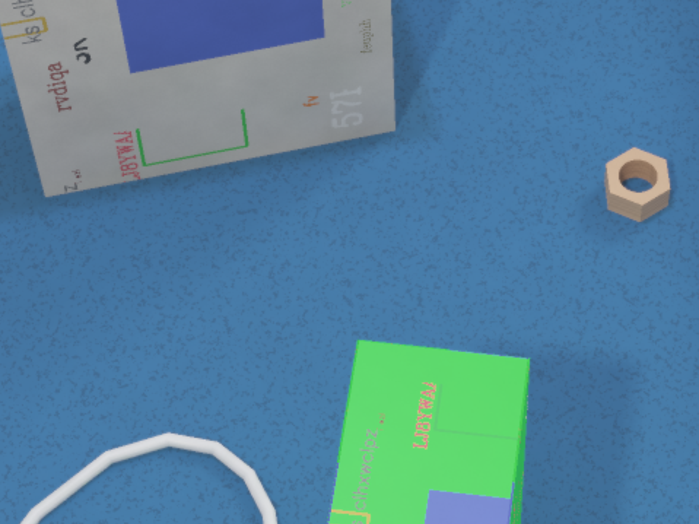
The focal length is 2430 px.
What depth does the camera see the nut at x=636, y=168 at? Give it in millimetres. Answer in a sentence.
Its depth is about 1036 mm.
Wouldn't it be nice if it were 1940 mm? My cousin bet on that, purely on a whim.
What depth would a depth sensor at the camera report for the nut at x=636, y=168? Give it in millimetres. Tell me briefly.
Roughly 1036 mm from the viewpoint.
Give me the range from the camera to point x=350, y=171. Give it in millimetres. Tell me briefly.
Approximately 1048 mm.
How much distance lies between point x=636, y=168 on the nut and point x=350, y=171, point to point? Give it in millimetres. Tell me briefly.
Roughly 123 mm.
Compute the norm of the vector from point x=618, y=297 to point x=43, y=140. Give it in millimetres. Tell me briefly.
Close to 248 mm.
